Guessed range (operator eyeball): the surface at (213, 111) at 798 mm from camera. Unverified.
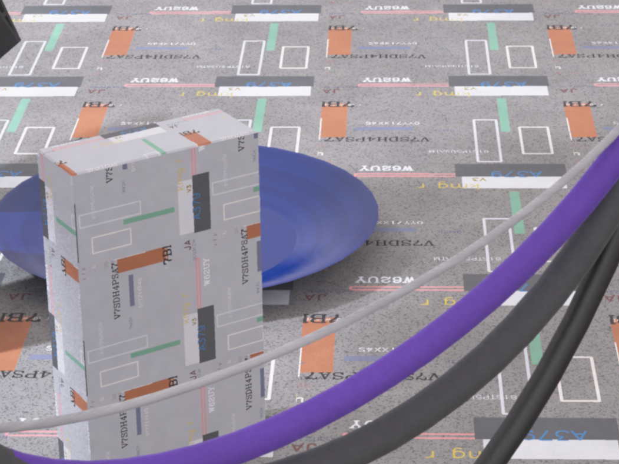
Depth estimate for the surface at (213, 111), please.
1010 mm
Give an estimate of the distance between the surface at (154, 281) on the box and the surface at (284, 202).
346 mm
